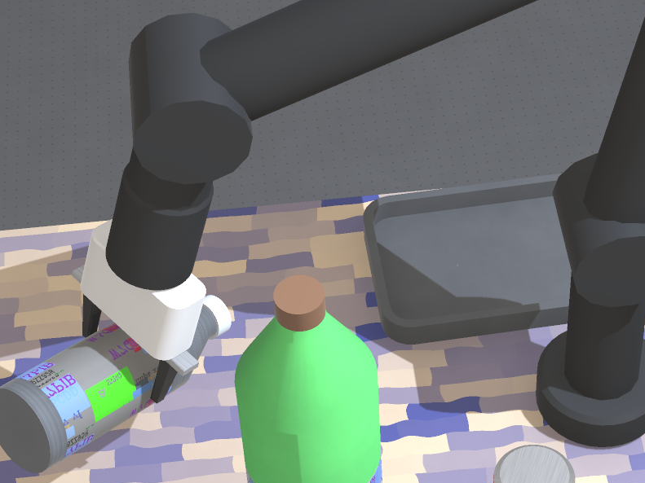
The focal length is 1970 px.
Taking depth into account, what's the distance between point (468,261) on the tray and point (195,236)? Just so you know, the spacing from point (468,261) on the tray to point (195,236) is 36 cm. 36 cm
